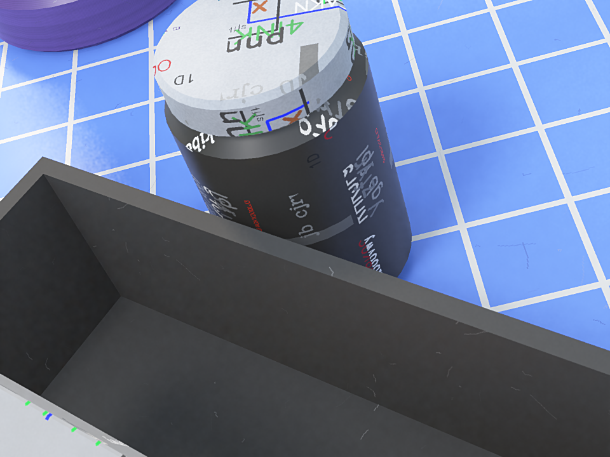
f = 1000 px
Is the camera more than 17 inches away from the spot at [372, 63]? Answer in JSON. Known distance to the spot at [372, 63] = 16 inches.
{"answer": false}
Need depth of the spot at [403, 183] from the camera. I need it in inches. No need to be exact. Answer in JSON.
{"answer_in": 14}
